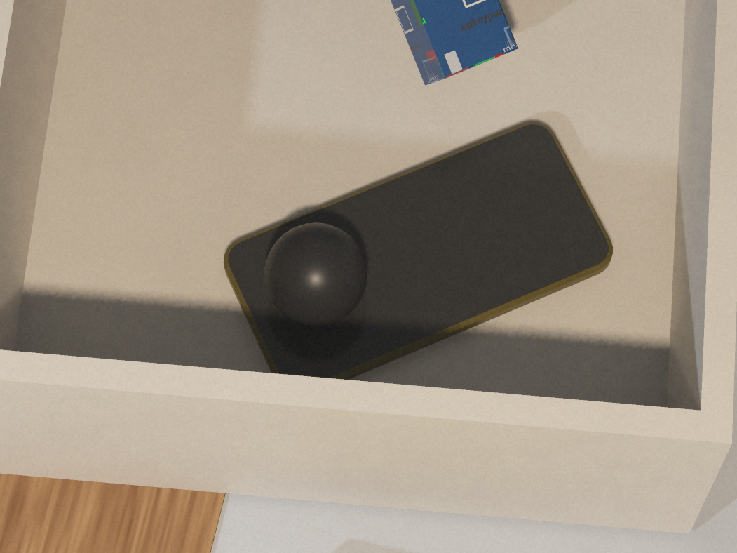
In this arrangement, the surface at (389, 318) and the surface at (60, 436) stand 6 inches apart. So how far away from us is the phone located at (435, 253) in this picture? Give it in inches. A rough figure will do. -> 41 inches
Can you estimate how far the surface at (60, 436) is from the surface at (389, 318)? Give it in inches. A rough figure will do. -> 6 inches
